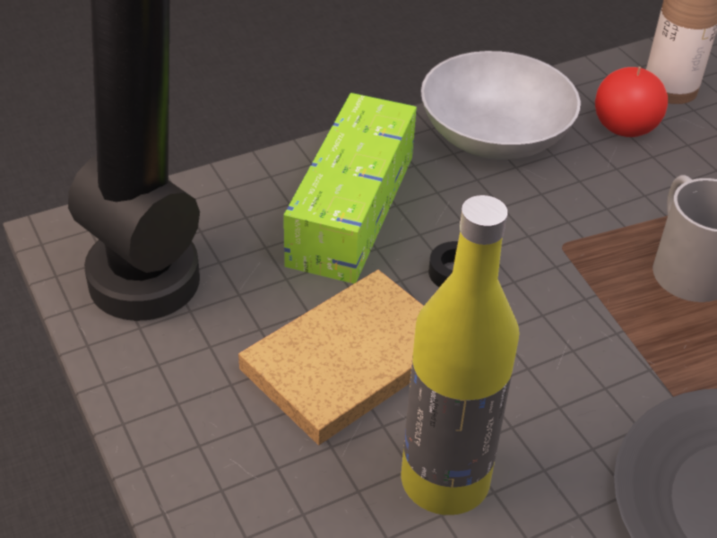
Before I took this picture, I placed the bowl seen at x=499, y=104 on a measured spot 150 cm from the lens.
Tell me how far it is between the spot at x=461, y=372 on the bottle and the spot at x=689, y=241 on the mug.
Around 42.6 cm.
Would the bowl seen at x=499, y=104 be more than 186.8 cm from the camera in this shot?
No.
